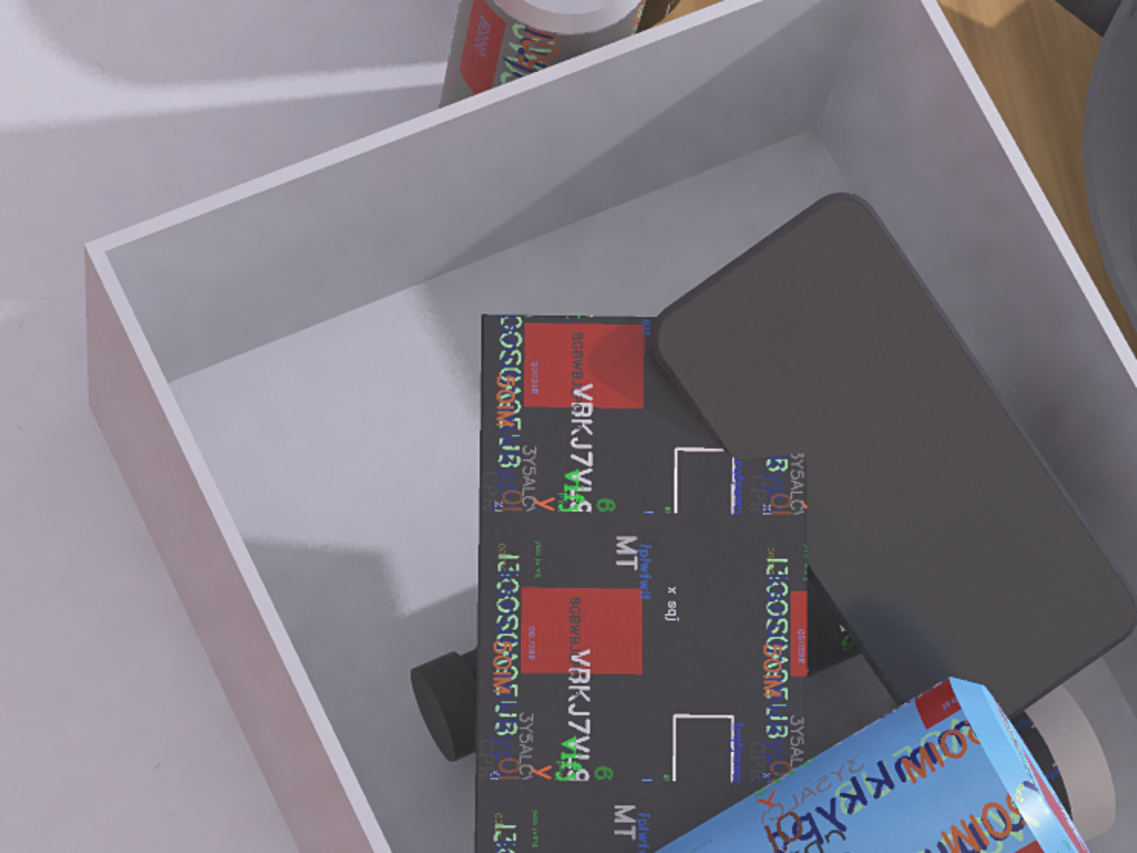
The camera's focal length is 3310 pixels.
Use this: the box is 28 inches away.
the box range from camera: 28 inches
